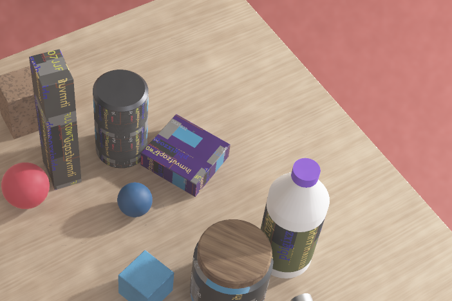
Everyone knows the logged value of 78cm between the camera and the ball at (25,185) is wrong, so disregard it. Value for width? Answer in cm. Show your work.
Distance ≈ 108.8 cm
Edge pixels: (1, 185), (49, 185)
Size in pixels = 49 - 1 = 48 px
Focal length ≈ 910 px
Physical size = distance * size in pixels / focal length = 108.8 * 48 / 910 = 5.7 cm
